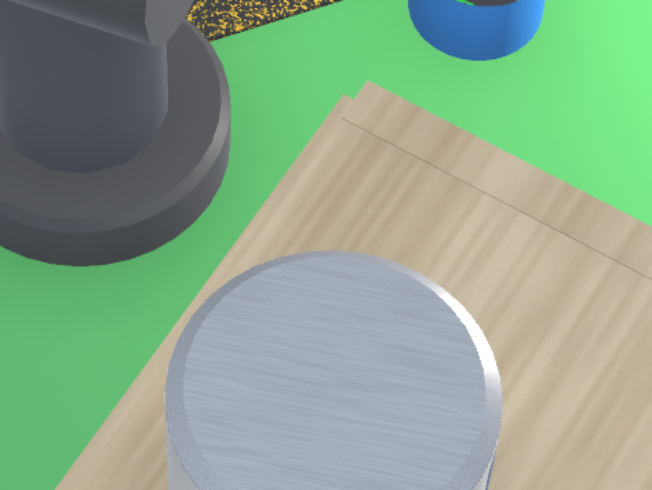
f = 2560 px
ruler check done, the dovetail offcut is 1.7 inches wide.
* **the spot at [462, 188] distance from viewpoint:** 28.1 inches
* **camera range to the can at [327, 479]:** 21.5 inches
